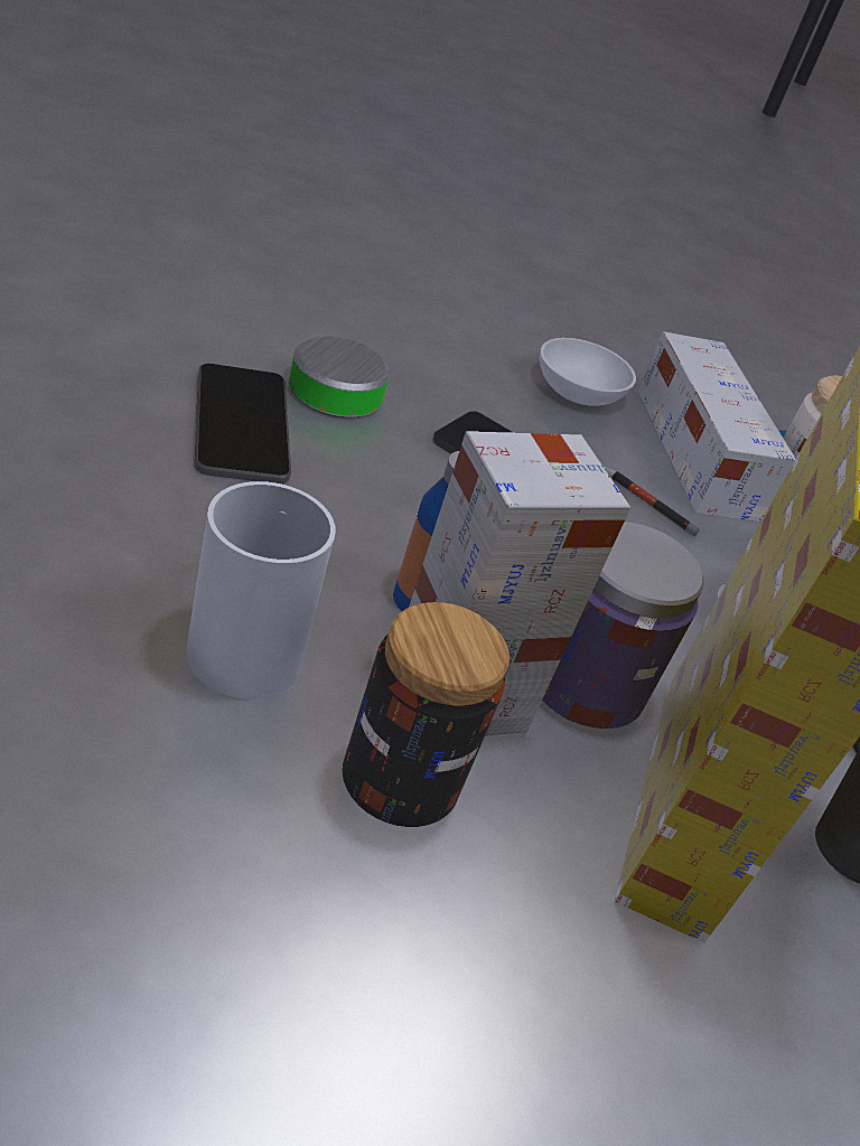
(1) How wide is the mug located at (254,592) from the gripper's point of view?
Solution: 7 cm
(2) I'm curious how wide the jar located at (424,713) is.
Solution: 7 cm
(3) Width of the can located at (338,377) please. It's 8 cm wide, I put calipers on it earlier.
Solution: 8 cm
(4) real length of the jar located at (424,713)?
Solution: 13 cm
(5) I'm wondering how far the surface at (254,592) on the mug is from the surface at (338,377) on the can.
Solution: 34 cm
